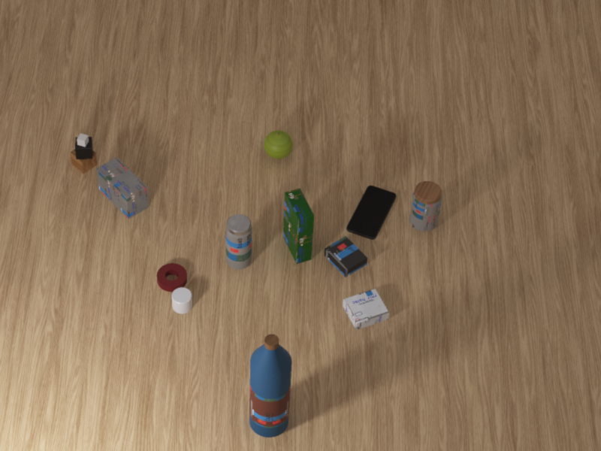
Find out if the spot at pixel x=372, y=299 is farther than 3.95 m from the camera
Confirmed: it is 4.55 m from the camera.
Yep.
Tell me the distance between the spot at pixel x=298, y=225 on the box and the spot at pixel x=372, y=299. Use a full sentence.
From the spot at pixel x=298, y=225 on the box to the spot at pixel x=372, y=299 it is 0.31 m.
